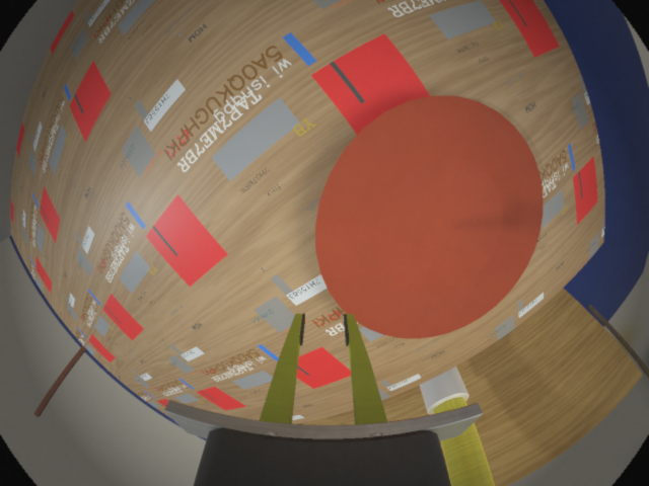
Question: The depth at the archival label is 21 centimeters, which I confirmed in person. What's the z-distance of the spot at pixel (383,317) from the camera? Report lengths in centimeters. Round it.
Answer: About 24 centimeters

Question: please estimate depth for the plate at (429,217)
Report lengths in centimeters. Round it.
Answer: About 20 centimeters

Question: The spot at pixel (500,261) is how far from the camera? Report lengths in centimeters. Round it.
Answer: About 22 centimeters

